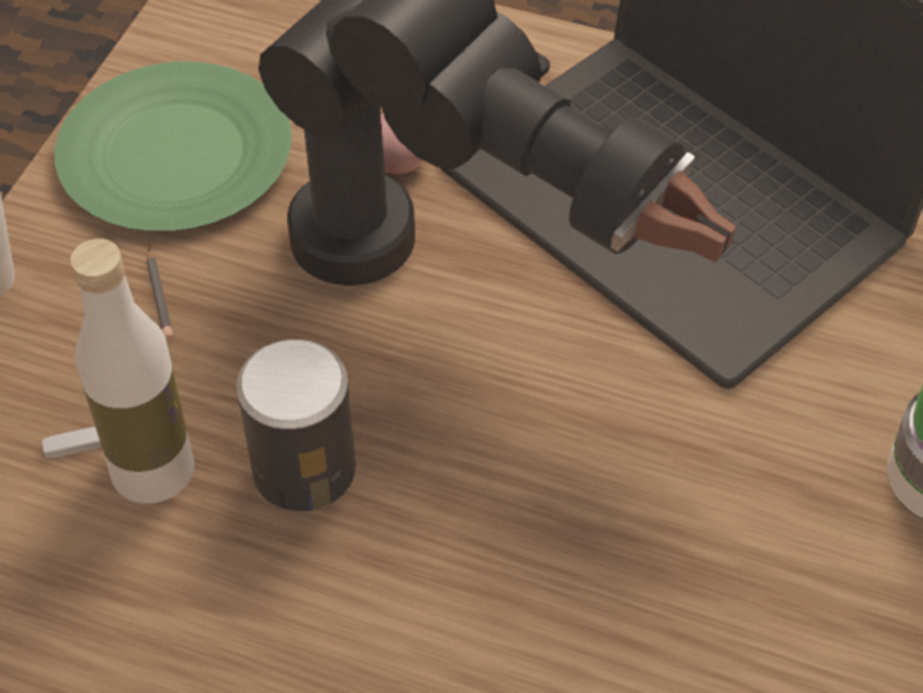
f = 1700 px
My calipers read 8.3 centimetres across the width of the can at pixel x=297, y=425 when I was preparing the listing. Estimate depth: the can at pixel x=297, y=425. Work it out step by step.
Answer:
Physical span = 8.3 cm, as given
Endpoints: (245, 434), (350, 417)
Span in pixels = sqrt((350 - 245)**2 + (434 - 417)**2) = 106 px
Depth = focal length * physical span / span in pixels = 1700 * 8.3 / 106 = 133.1 cm
